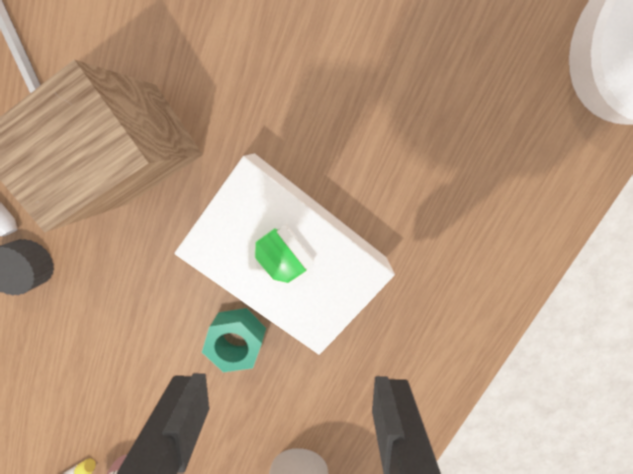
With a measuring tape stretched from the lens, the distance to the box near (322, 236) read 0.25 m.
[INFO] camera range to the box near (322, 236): 0.25 m.
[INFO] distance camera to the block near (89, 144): 0.19 m.
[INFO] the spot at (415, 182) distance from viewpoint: 0.28 m.
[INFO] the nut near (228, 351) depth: 0.32 m.
